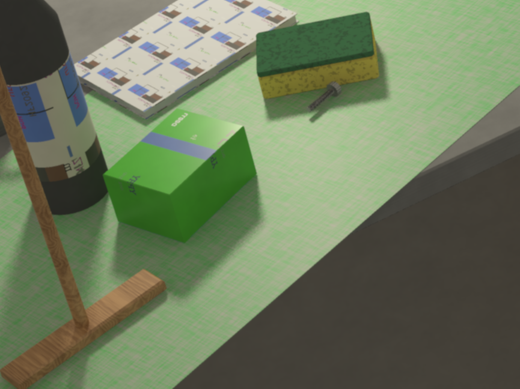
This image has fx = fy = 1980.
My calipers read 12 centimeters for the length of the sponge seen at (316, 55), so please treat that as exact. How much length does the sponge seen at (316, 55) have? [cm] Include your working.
Physical size = 12.0 cm (given)
Answer: 12.0 cm
